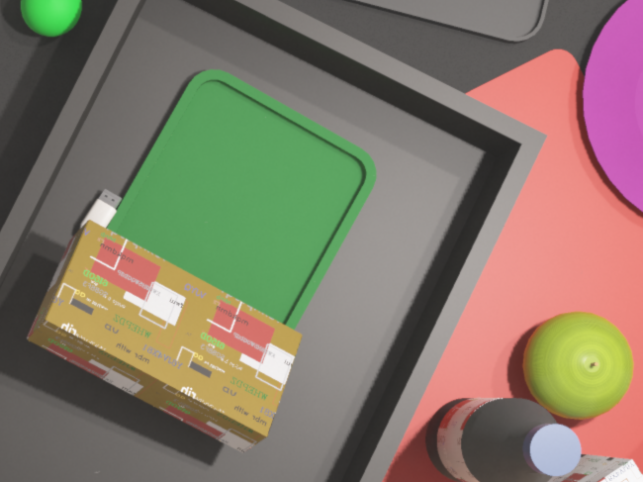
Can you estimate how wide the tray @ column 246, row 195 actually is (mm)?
149

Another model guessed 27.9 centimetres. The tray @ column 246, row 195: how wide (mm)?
149

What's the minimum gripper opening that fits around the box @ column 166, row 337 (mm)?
90

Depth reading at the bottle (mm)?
1137

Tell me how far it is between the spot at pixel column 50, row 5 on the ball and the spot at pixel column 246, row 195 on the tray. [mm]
191

